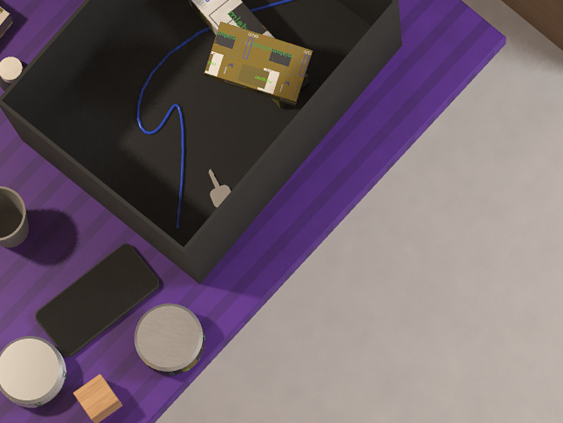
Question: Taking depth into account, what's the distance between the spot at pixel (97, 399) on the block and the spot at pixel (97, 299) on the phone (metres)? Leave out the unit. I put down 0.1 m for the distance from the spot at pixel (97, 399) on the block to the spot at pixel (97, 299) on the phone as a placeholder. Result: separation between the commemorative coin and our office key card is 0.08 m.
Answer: 0.13

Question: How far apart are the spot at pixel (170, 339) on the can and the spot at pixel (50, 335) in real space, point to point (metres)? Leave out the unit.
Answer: 0.16

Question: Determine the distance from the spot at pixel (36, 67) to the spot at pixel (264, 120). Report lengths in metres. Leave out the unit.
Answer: 0.31

